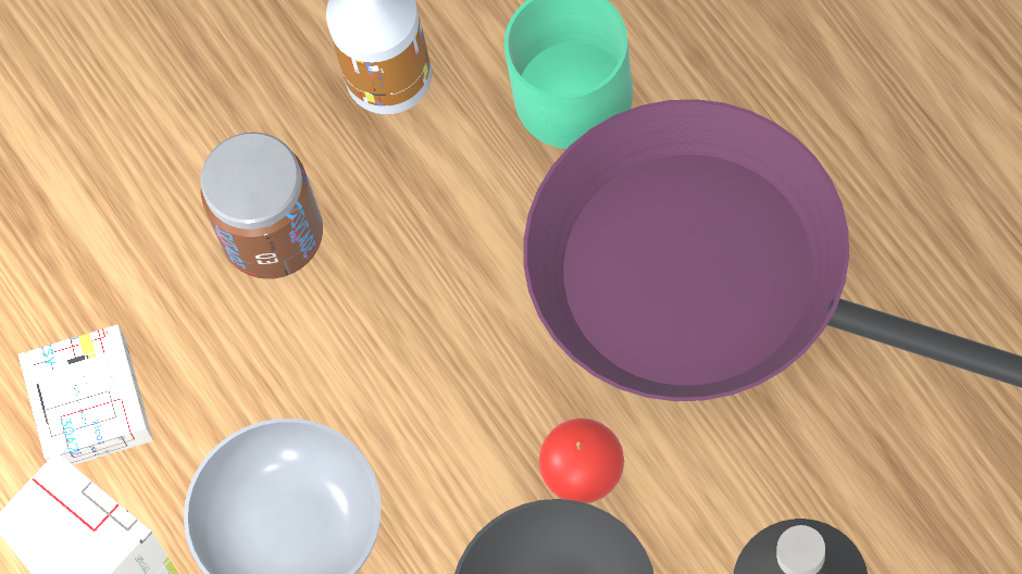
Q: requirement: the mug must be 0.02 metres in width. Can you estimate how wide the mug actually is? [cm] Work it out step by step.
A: Depth ≈ 233.0 cm
Edge pixels: (513, 92), (623, 24)
Span in pixels = √((623 - 513)² + (92 - 24)²) = 129 px
Focal length ≈ 3140 px
Actual span = depth × span in pixels / focal length = 233.0 × 129 / 3140 = 9.6 cm
